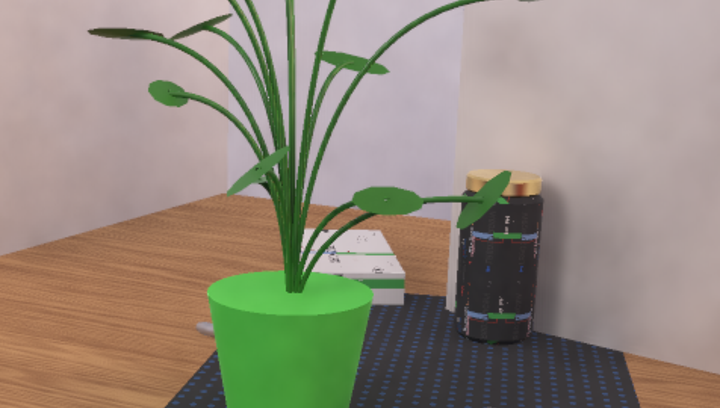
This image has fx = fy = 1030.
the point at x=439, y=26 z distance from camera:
4566mm.
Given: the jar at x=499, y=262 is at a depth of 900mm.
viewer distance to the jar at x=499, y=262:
900mm.
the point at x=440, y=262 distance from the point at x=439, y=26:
3469mm.
